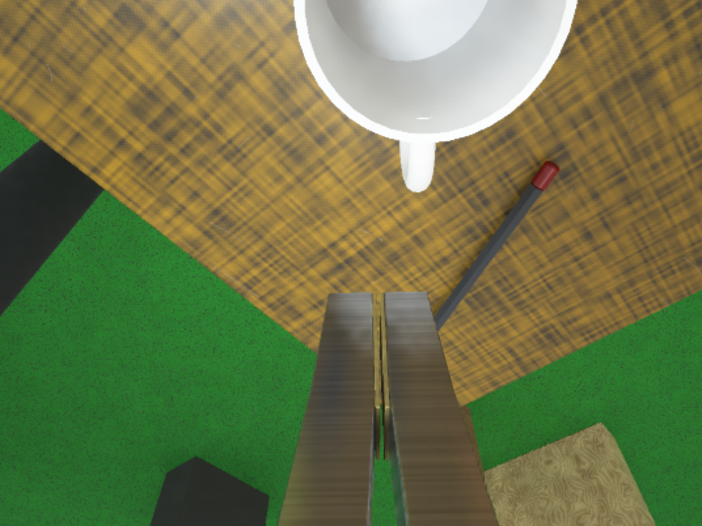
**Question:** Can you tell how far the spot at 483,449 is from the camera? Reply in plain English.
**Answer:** Roughly 1817 mm.

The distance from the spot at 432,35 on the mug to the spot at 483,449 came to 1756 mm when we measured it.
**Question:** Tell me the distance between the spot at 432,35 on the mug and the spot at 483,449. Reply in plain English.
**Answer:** 1756 mm, going by the figure you gave.

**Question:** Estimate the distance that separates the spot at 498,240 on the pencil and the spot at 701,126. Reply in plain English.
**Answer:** I get 115 mm.

